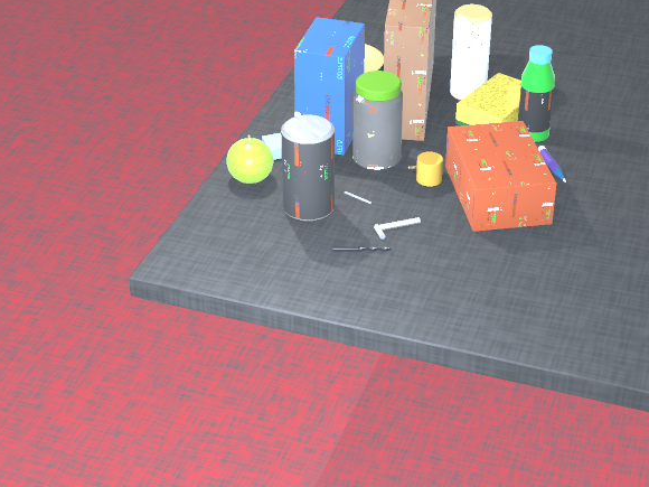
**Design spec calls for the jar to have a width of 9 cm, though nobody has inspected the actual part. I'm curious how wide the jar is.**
6 cm.

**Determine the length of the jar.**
13 cm.

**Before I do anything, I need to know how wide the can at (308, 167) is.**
6 cm.

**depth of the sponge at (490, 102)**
194 cm.

